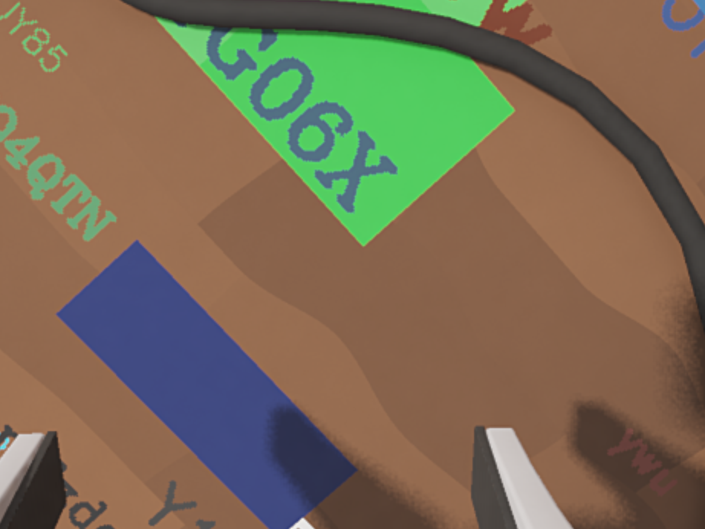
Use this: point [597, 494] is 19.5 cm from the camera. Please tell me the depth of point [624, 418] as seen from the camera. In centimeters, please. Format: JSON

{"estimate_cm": 19.2}

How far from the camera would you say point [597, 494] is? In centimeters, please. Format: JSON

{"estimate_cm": 19.5}

